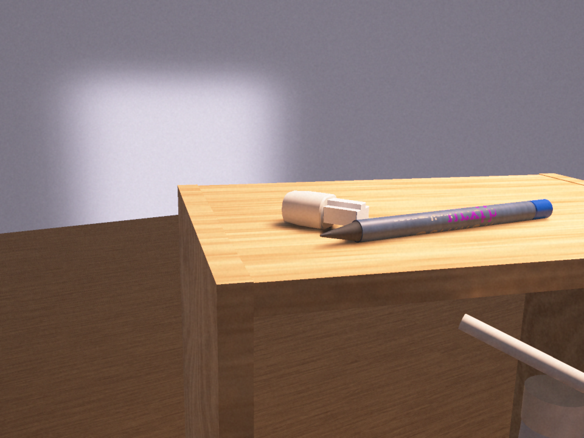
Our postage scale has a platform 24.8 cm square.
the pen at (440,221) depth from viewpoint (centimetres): 23.6
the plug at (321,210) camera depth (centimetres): 23.7
